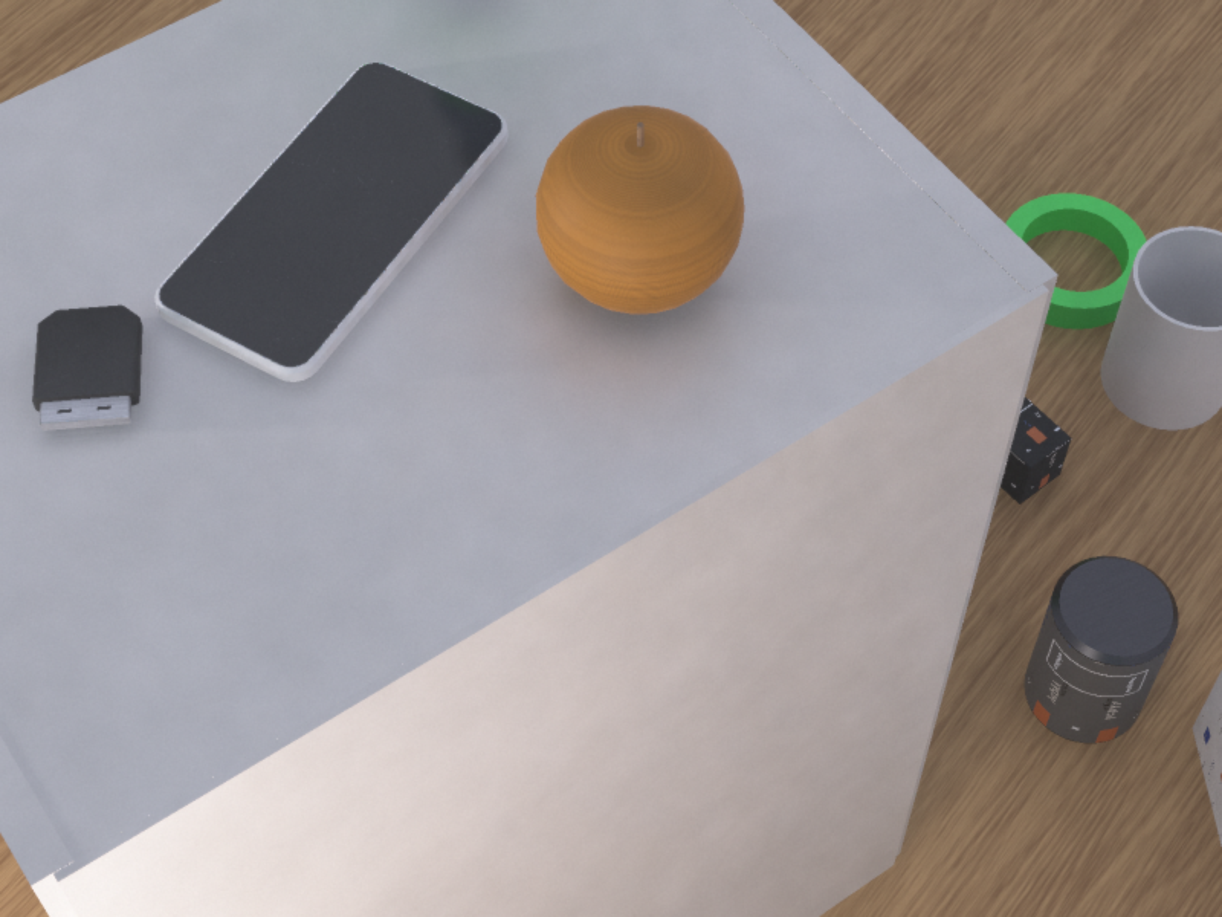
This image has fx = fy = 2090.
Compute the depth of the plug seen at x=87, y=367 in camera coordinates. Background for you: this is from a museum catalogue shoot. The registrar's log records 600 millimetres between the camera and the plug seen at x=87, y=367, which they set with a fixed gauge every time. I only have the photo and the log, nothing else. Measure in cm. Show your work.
Depth = 60.0 cm (your figure)
Answer: 60.0 cm
